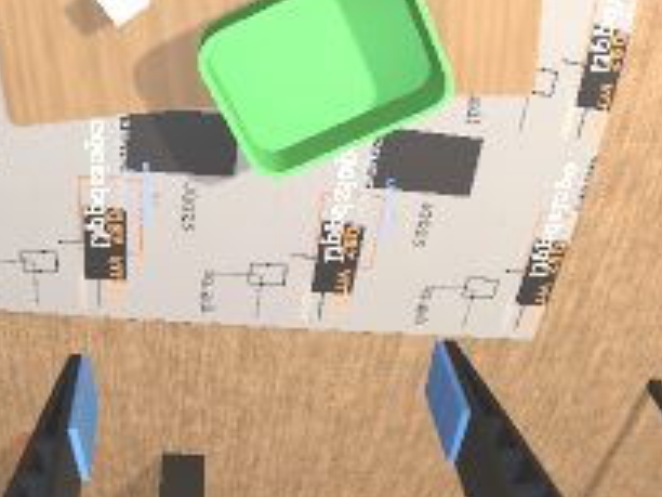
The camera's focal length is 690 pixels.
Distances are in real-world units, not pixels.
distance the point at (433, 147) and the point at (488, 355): 1487 millimetres
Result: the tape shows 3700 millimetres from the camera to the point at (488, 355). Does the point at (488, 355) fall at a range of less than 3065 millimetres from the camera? no
